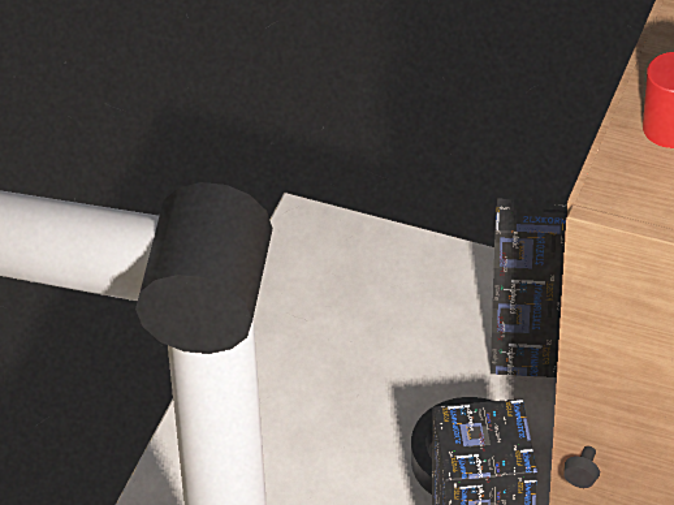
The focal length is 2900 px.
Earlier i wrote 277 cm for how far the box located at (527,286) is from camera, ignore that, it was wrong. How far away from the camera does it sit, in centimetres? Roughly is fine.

248 cm

